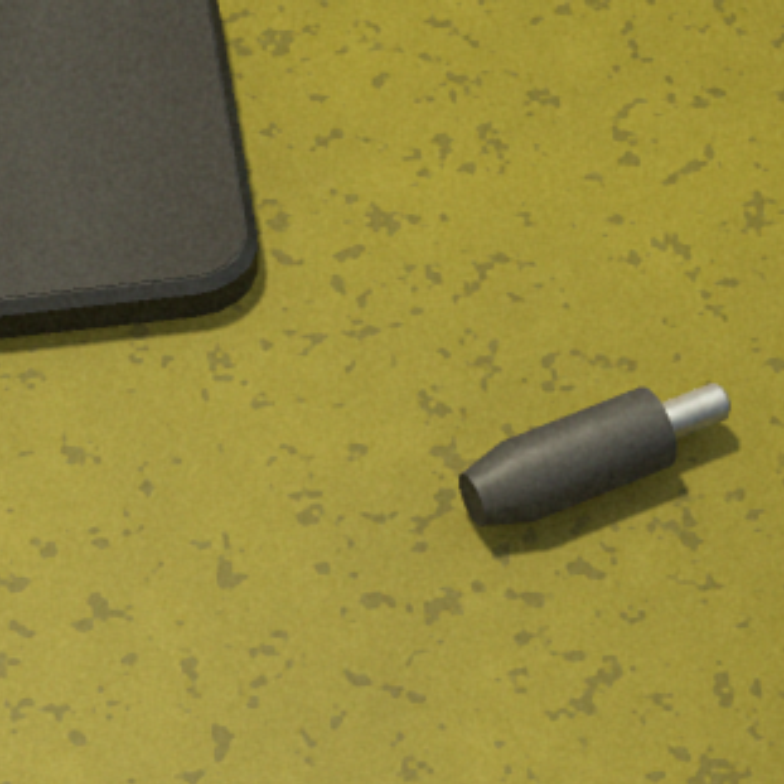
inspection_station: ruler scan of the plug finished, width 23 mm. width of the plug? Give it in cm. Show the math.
True size = 2.3 cm, as given
No estimate is needed, so the answer is 2.3 cm.
